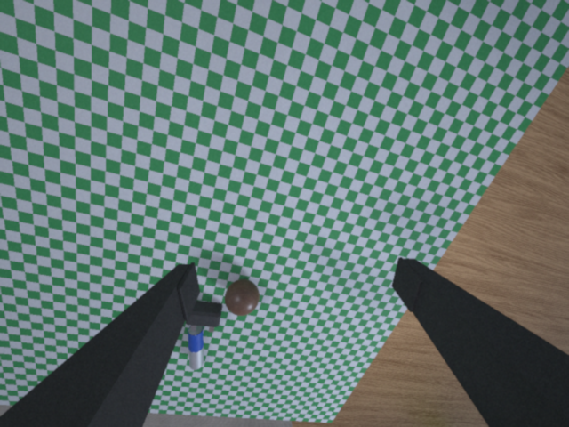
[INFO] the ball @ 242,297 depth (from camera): 24 cm
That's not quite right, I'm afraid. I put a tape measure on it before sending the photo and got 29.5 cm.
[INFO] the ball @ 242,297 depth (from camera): 29.5 cm
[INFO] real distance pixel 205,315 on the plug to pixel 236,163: 22.1 cm
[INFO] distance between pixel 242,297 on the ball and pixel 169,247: 12 cm
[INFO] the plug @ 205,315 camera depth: 32.2 cm
